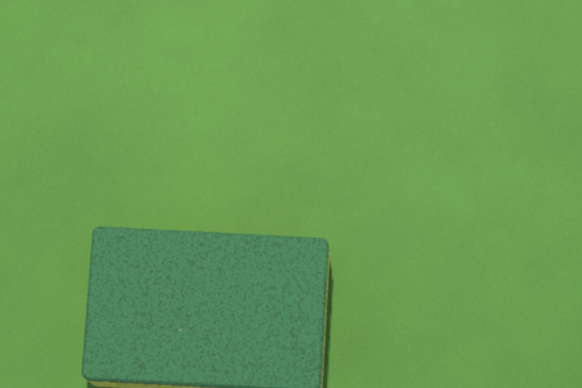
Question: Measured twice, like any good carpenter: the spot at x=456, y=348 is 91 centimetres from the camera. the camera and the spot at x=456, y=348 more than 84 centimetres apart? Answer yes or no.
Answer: Yes

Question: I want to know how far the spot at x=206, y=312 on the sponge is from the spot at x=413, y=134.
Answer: 13 centimetres

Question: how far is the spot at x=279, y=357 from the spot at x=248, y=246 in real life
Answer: Straight line: 5 centimetres.

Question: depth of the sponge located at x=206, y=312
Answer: Depth: 88 centimetres.

